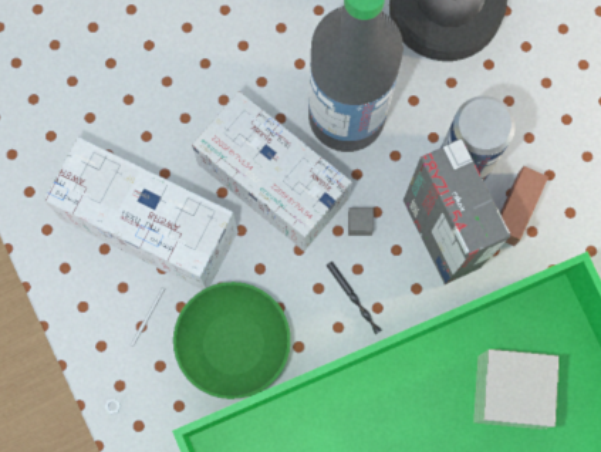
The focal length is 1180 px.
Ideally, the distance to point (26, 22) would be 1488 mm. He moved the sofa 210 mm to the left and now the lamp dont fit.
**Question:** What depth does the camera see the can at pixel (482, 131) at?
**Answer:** 1015 mm

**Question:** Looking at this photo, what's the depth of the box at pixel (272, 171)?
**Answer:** 1070 mm

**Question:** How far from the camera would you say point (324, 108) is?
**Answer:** 1043 mm

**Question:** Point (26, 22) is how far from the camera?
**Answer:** 1175 mm

